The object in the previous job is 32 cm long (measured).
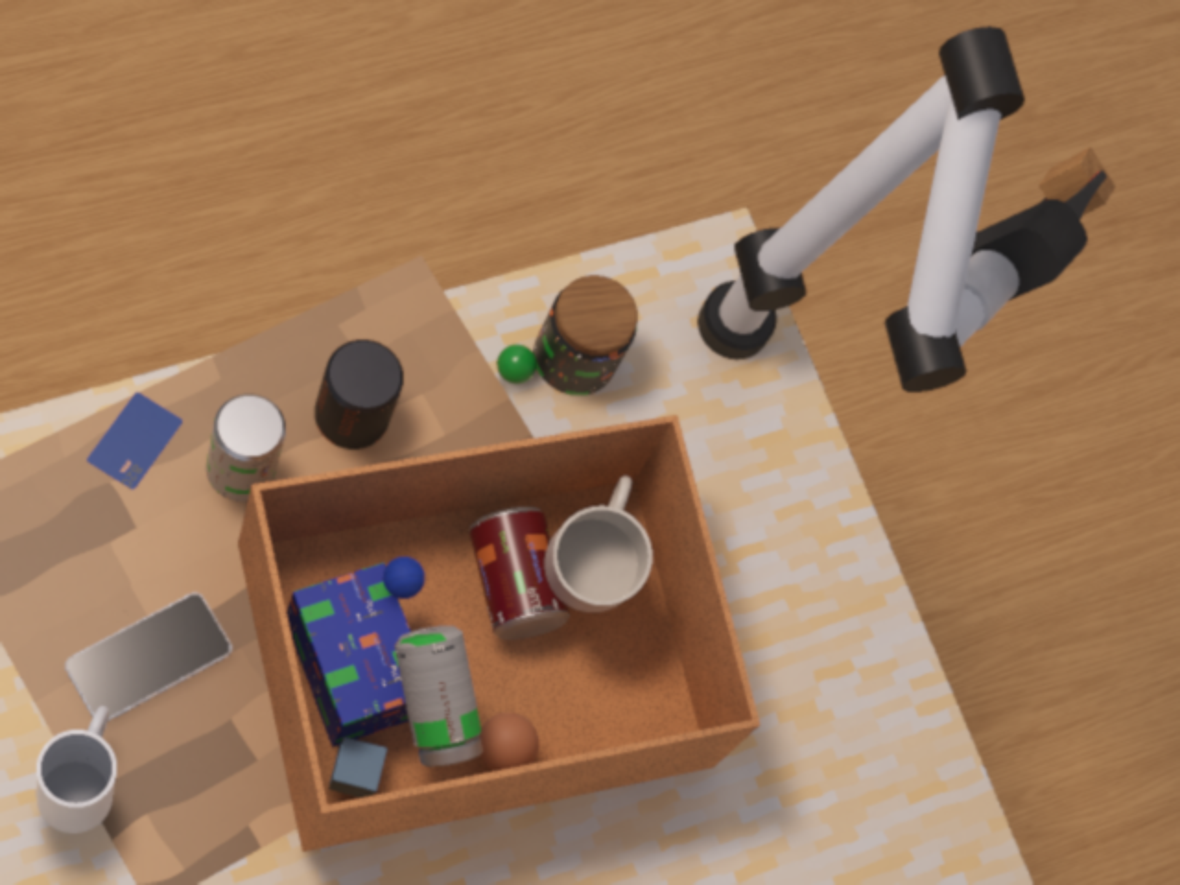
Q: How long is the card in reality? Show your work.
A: Distance ≈ 244.5 cm
Opposite edges: (109, 475), (159, 406)
Size in pixels = √((159 - 109)² + (475 - 406)²) = 85 px
Focal length ≈ 2570 px
Real size = distance · size in pixels / focal length = 244.5 · 85 / 2570 = 8.1 cm
